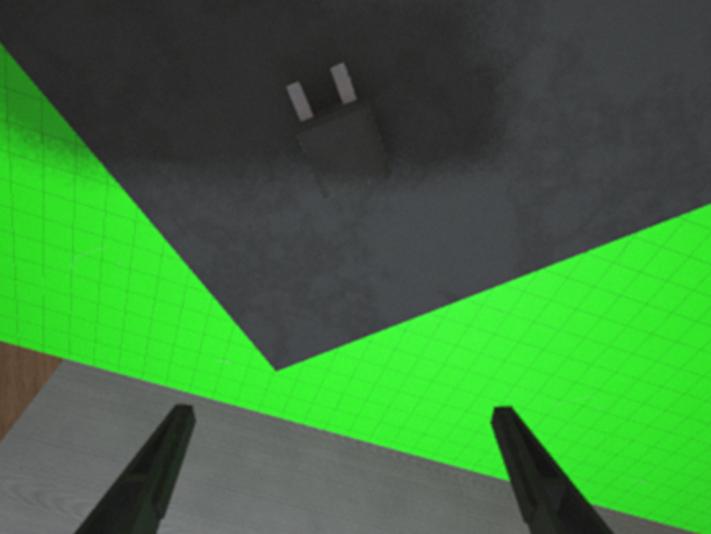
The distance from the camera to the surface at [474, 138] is 243 mm.
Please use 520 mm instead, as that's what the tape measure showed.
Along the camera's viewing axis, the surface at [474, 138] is 520 mm out.
